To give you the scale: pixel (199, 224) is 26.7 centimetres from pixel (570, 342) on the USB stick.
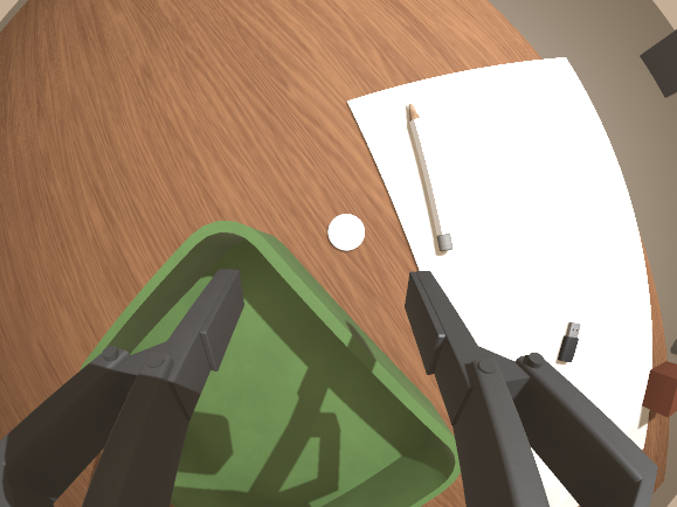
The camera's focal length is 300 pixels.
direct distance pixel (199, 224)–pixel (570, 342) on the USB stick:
26.7 centimetres
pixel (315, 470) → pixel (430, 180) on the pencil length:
20.2 centimetres
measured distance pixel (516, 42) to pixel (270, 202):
24.1 centimetres
